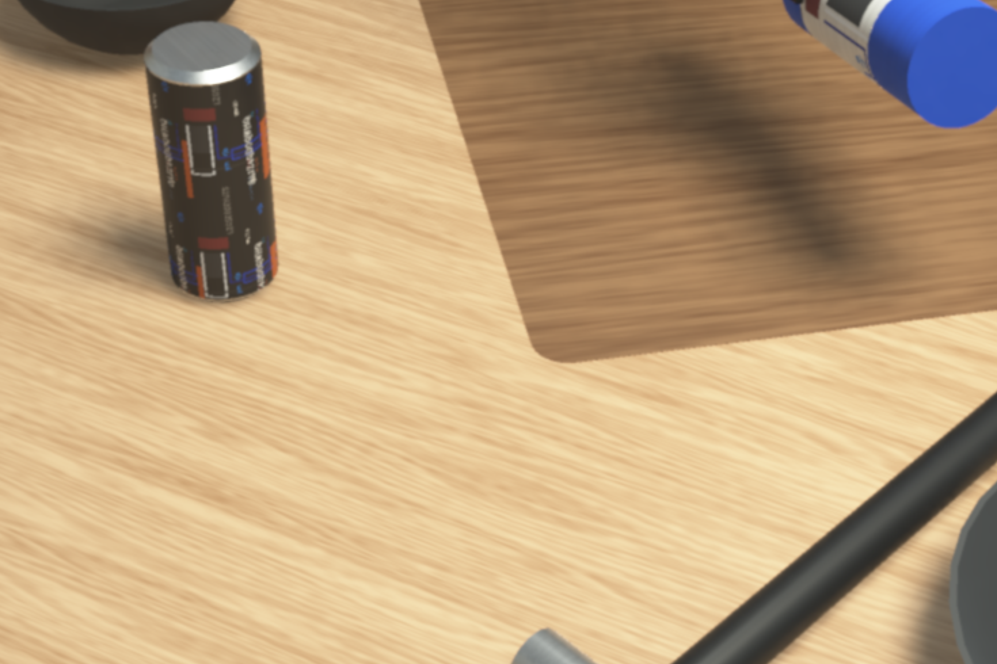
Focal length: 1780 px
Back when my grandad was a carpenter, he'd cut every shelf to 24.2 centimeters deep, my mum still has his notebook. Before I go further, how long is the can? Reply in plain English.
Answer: Roughly 13.9 centimeters.
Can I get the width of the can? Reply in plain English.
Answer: Close to 5.2 centimeters.
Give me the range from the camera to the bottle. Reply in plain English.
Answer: The camera is 83.2 centimeters from the bottle.
